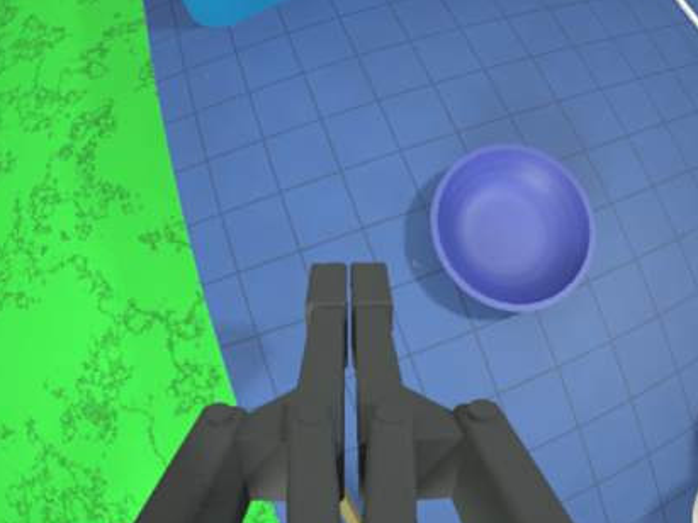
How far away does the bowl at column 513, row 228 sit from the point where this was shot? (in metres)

~0.227 metres

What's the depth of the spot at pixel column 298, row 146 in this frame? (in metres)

~0.246 metres

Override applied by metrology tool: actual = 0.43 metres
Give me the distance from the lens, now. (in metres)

0.43 metres

